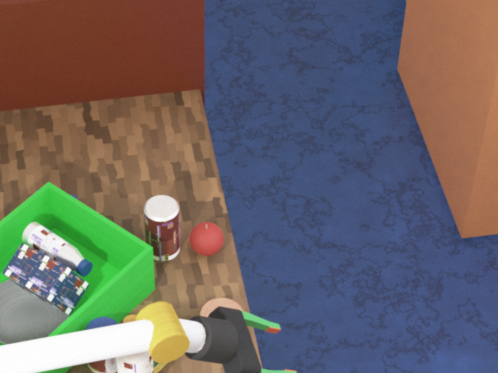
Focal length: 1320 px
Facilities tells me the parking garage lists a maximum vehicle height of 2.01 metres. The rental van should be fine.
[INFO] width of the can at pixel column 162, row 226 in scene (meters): 0.06
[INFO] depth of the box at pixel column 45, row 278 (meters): 2.34
